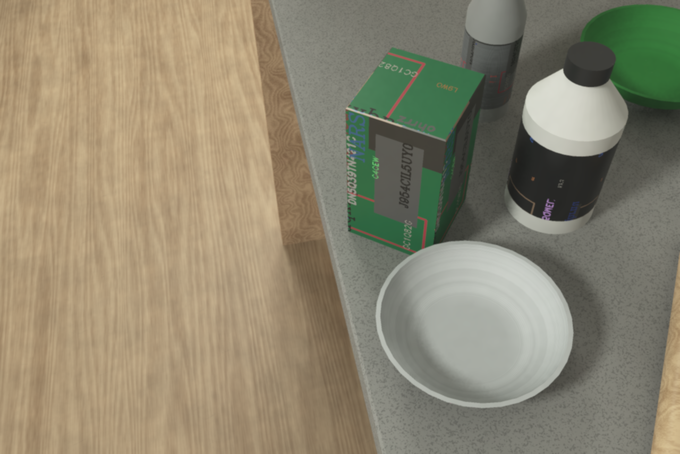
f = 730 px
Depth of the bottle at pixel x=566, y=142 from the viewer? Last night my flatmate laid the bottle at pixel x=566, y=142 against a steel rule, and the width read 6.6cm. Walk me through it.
Physical span ≈ 6.6 cm (your figure)
Endpoints: (521, 120), (614, 154)
Span in the image = √((614 - 521)² + (154 - 120)²) = 99 px
Depth = focal length × physical span / span in the image = 730 × 6.6 / 99 = 48.7 cm
